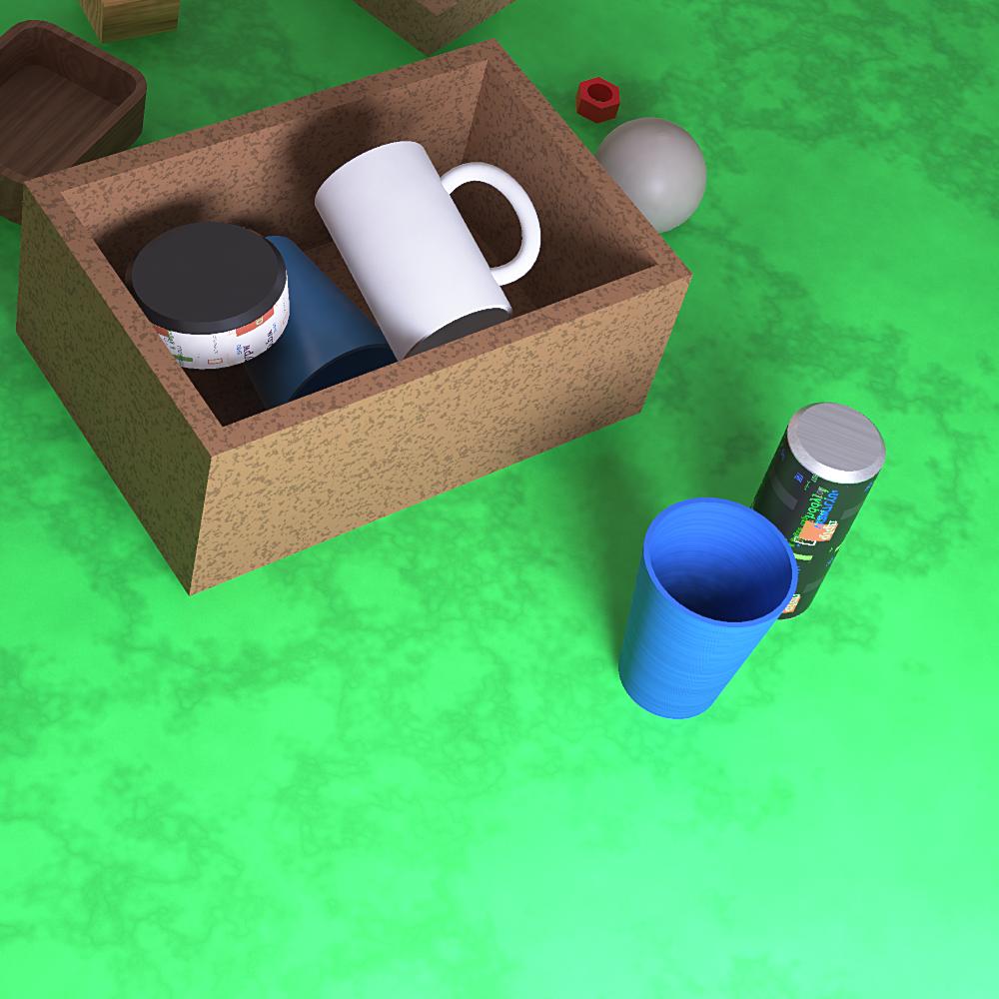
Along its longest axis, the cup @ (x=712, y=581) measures 12 centimeters.
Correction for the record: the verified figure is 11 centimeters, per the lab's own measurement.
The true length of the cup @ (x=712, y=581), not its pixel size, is 11 centimeters.
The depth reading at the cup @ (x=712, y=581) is 116 centimeters.
